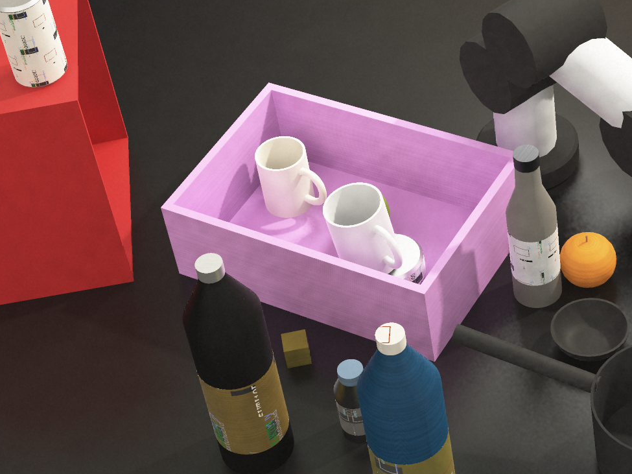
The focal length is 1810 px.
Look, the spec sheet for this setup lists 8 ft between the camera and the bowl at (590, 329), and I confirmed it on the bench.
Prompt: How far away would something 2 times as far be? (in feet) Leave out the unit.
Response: 16

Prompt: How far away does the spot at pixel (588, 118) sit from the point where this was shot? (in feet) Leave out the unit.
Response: 9

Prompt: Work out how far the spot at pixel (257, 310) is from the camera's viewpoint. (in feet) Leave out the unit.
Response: 7

